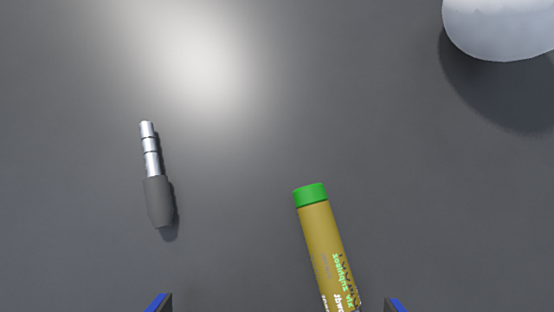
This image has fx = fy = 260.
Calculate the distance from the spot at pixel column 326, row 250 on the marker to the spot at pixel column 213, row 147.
7 cm
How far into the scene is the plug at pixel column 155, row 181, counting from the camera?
12 cm
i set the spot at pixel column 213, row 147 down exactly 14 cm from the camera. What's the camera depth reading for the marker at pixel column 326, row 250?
11 cm
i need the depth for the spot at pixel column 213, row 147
14 cm
